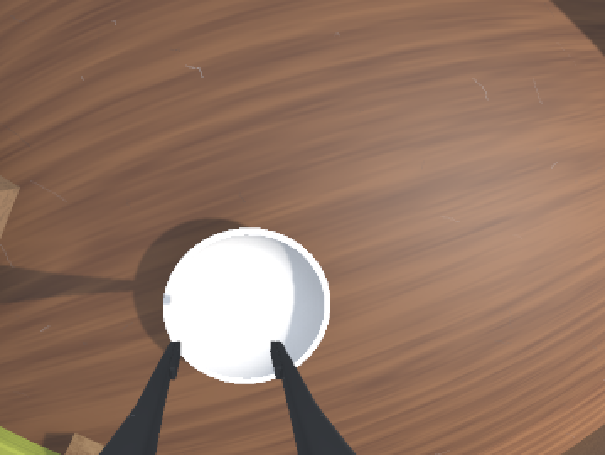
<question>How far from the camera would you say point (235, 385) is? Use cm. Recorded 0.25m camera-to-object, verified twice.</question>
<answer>It's 25 cm away.</answer>
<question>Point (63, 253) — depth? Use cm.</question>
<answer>Depth: 21.3 cm.</answer>
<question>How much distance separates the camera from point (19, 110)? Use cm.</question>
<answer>The depth is 19.2 cm.</answer>
